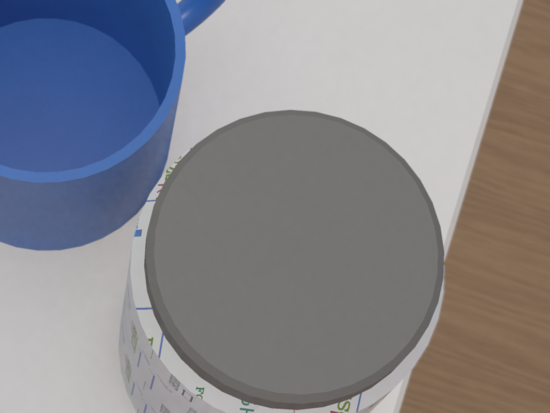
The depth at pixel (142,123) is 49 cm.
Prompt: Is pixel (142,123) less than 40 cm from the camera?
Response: no

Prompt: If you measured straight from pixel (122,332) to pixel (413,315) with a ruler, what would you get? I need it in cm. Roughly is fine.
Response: I get 9 cm.

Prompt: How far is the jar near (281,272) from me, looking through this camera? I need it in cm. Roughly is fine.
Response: The depth is 38 cm.

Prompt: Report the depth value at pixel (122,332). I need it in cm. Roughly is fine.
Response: The camera is 45 cm from pixel (122,332).

